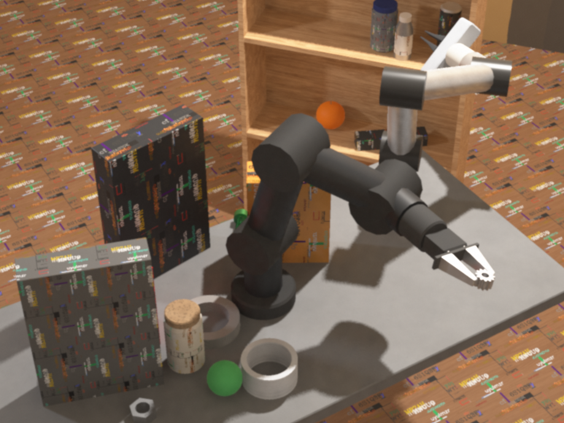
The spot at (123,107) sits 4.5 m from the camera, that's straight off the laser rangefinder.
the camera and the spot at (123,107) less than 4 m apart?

no

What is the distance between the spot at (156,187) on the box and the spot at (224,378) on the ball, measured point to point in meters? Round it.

0.4 m

